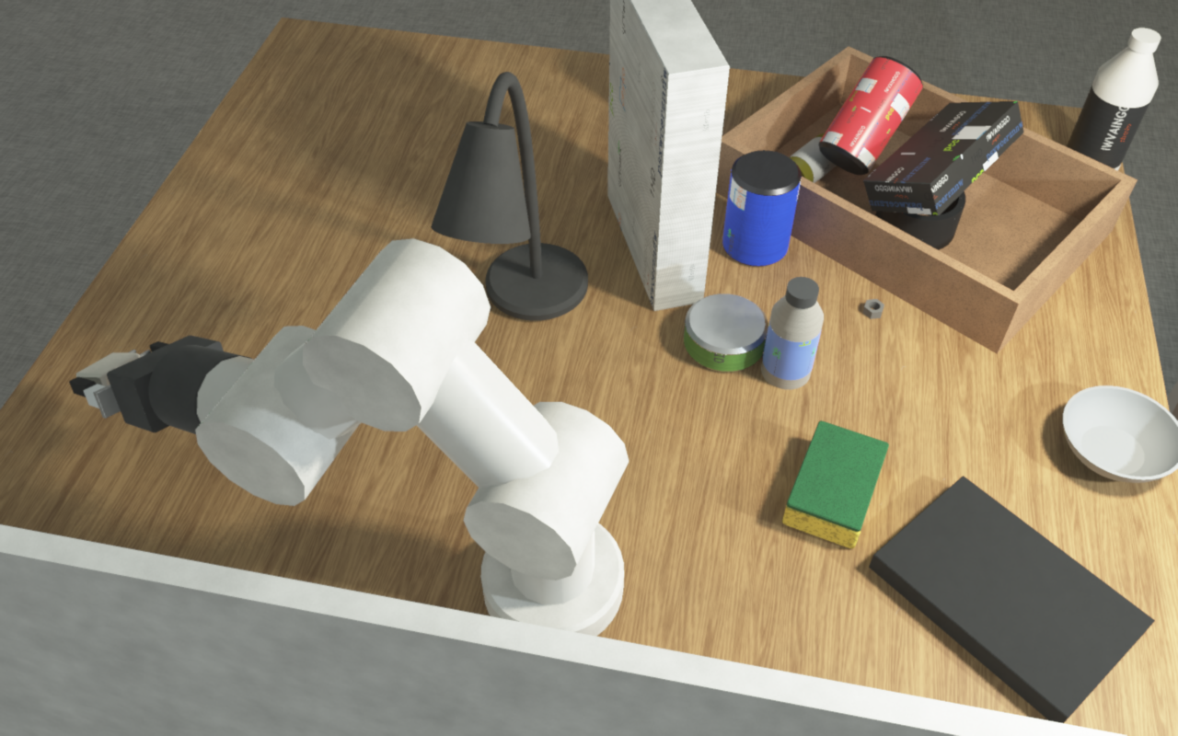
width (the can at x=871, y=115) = 6.4 cm
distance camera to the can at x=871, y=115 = 119.7 cm
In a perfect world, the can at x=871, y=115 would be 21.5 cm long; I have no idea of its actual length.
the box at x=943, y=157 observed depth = 113.5 cm
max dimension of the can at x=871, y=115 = 13.1 cm
